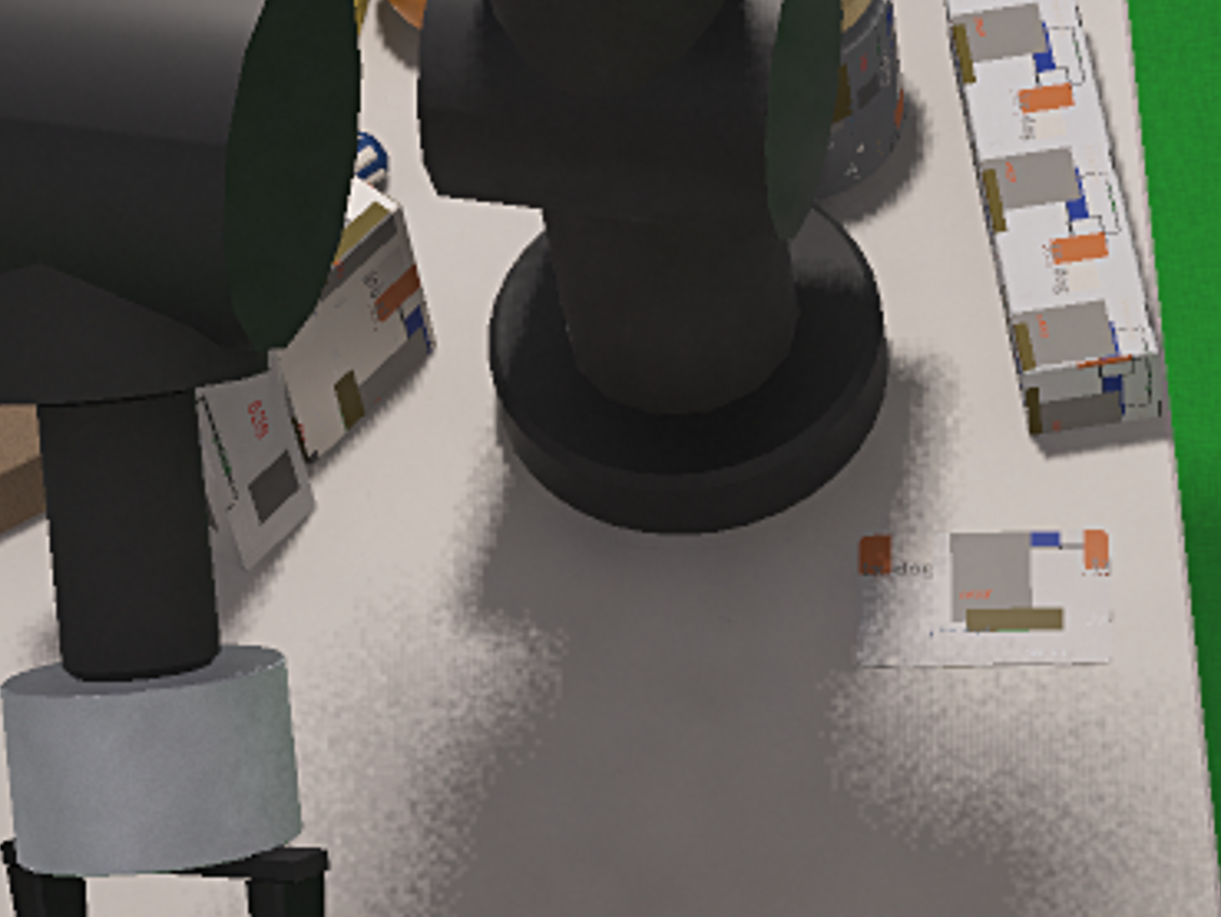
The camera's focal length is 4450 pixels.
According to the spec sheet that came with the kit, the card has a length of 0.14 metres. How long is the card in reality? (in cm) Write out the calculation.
Physical size ≈ 14.0 cm (as stated)
So the length is 14.0 cm.
